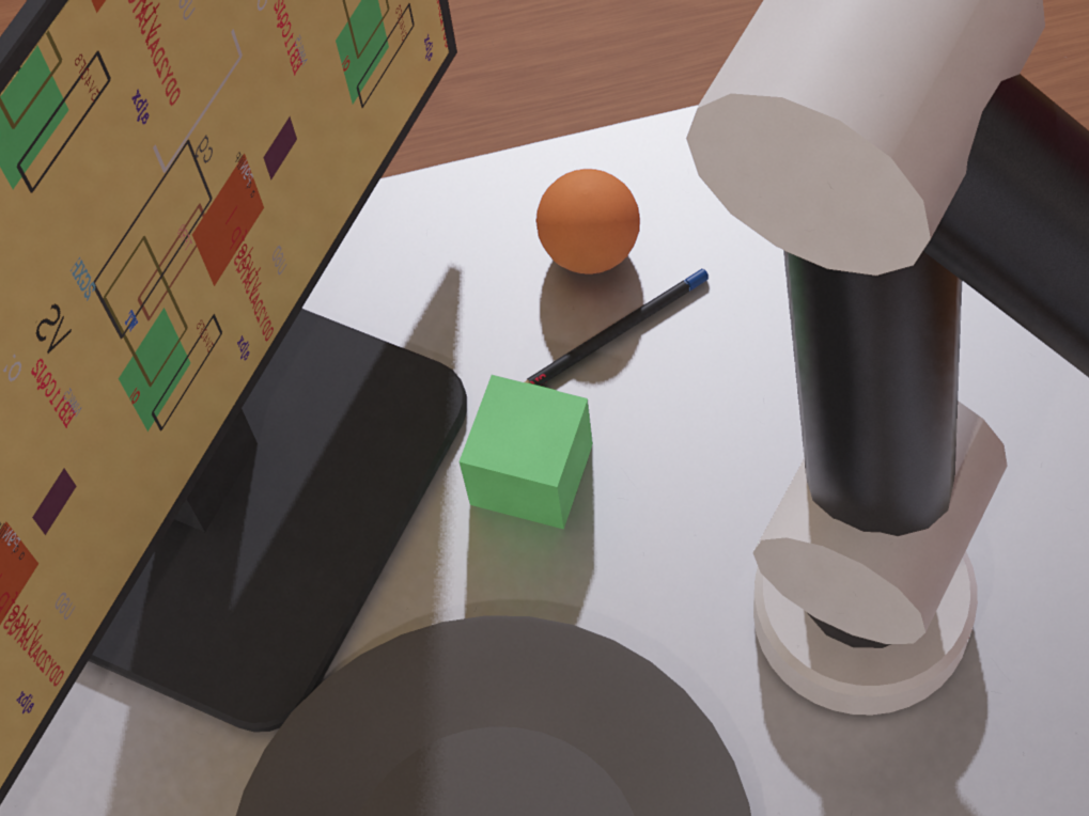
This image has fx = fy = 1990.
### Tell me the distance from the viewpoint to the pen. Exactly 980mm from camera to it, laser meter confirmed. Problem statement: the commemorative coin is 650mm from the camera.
980mm

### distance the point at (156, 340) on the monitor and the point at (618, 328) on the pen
About 260mm

